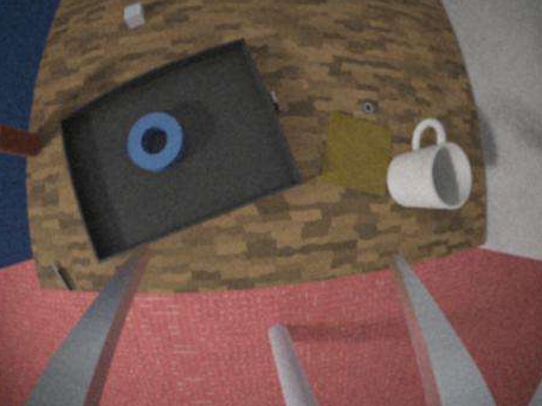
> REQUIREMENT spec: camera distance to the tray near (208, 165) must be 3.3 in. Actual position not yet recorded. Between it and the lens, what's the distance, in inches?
10.9 in
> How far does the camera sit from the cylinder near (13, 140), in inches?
7.5 in
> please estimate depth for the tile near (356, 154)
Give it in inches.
11.8 in
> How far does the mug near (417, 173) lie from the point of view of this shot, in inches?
9.7 in
